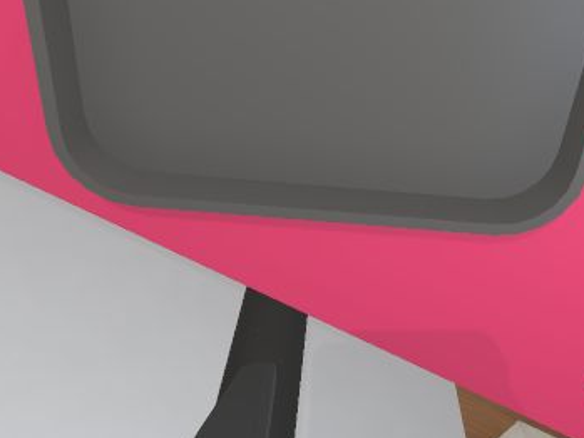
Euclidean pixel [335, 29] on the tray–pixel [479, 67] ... 8 cm.
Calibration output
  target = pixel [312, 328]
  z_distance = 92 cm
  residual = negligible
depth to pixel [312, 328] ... 92 cm.
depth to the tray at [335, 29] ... 30 cm.
